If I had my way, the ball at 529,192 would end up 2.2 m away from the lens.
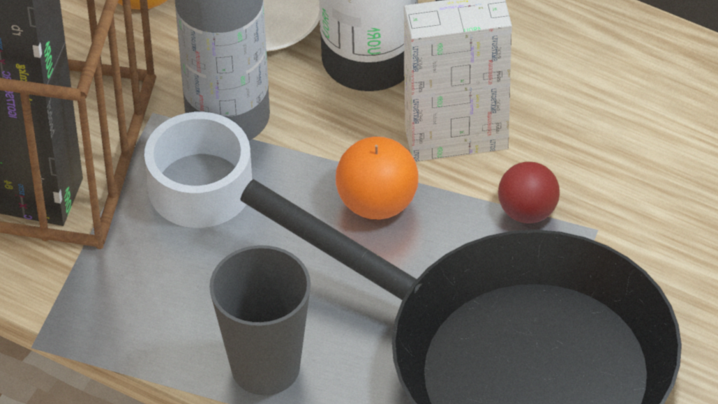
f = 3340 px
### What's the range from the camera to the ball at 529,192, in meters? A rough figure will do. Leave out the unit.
2.9

